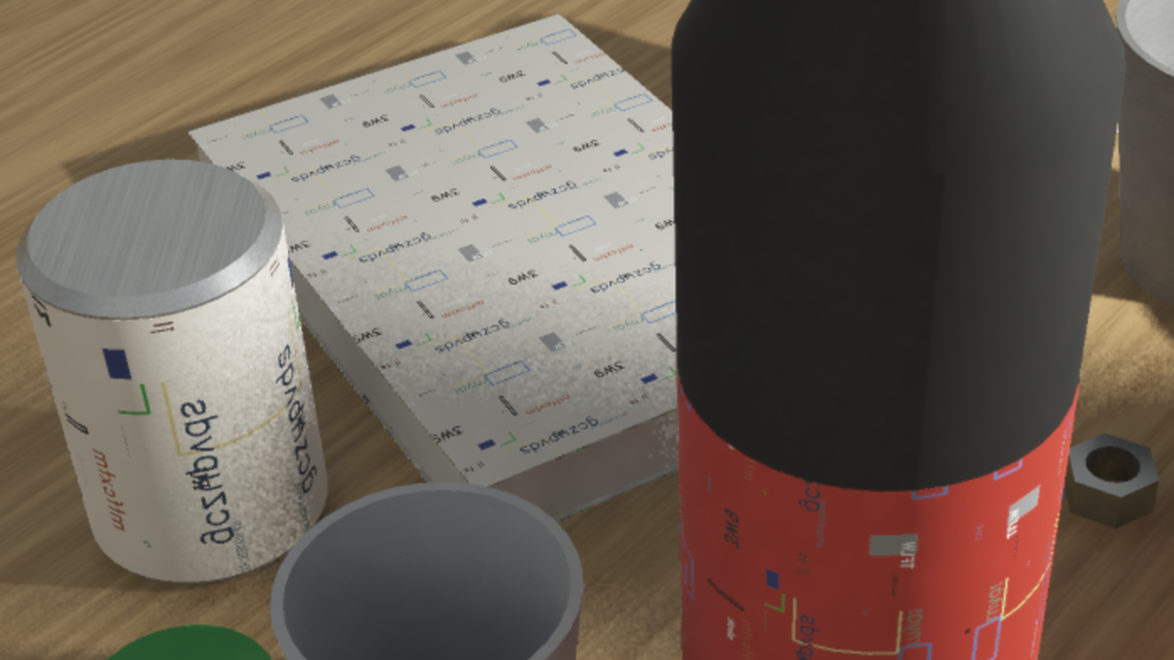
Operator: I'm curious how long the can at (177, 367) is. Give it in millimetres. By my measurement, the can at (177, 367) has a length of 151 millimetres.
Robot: 151
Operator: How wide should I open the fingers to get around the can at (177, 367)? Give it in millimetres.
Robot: 87
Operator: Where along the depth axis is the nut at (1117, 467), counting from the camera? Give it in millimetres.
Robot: 759
